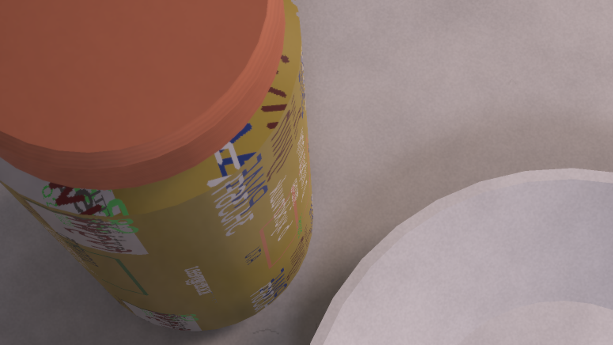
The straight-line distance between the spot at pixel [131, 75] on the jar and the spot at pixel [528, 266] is 15.7 centimeters.
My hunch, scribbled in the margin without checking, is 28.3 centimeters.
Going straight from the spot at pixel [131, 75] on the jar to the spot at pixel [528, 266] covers 15.7 centimeters.
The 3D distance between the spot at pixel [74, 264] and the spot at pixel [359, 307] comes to 8.1 centimeters.
